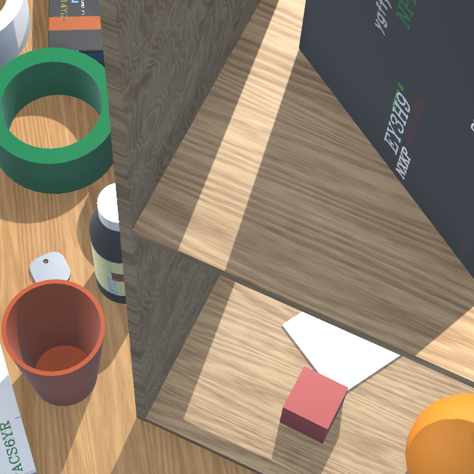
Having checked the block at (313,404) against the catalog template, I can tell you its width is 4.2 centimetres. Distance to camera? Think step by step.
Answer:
Real size ≈ 4.2 cm (as stated)
Endpoints: (290, 393), (336, 416)
Size in pixels = √((336 − 290)² + (416 − 393)²) = 51 px
Focal length ≈ 1330 px
Depth = focal length × real size / size in pixels = 1330 × 4.2 / 51 = 109.5 cm
